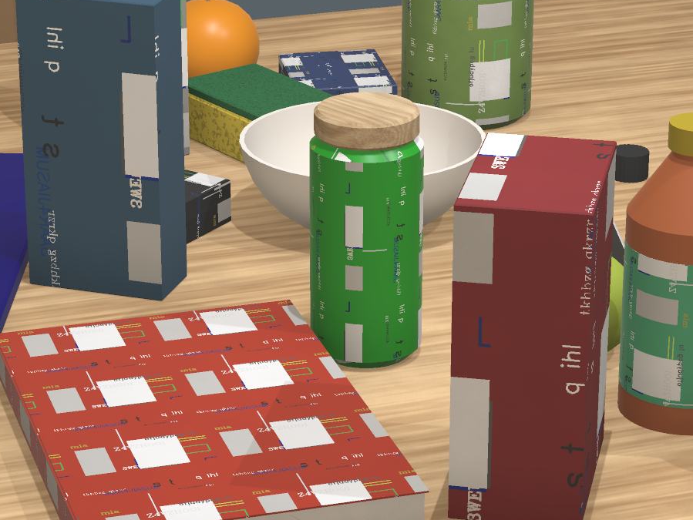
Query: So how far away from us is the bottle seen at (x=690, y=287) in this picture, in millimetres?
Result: 1262mm
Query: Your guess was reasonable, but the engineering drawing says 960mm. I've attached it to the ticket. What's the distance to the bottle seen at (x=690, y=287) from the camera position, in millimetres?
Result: 960mm
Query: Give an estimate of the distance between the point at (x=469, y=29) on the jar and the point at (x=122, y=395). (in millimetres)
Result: 382mm
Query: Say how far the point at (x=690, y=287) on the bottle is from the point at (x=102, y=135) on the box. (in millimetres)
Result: 272mm
